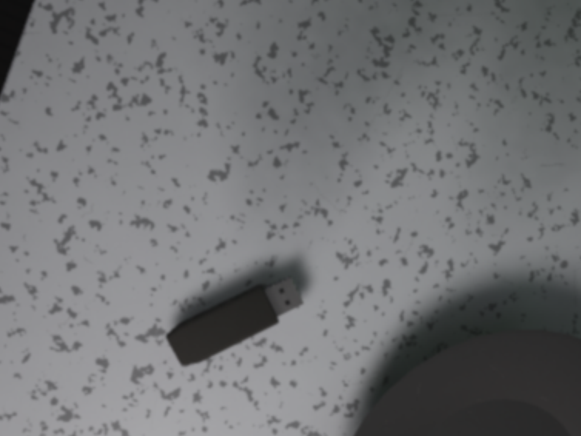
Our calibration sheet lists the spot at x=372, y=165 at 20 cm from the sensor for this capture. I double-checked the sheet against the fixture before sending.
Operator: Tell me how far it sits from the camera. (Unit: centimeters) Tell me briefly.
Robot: The stated value is 20 cm.
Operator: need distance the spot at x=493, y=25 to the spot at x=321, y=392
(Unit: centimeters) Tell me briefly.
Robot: I get 22 cm.
